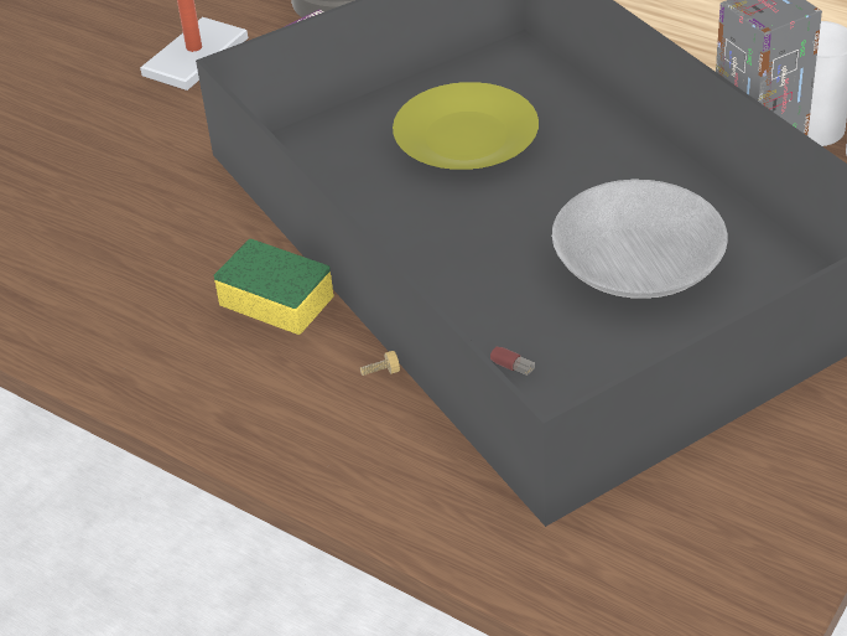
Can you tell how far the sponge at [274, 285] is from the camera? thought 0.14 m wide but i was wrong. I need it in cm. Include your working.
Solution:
Real span ≈ 6.9 cm
Edges: (260, 320), (286, 251)
Span in the image = √((286 − 260)² + (320 − 251)²) = 74 px
Focal length ≈ 1570 px
Depth = focal length × real span ÷ span in the image = 1570 × 6.9 ÷ 74 = 146.4 cm
